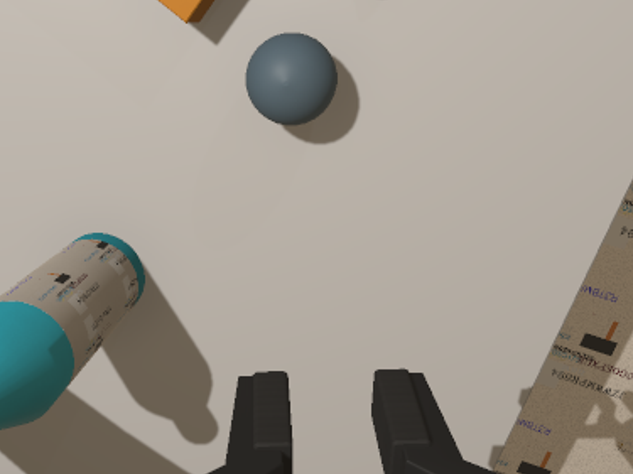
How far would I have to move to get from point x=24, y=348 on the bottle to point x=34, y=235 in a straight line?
168 mm.

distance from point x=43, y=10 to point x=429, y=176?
286 mm.

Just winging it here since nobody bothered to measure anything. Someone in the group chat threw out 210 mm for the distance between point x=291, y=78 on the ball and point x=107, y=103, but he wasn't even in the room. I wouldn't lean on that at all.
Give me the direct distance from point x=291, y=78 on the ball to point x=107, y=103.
149 mm.

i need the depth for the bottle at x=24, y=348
328 mm.

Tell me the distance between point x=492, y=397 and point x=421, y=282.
102 mm.

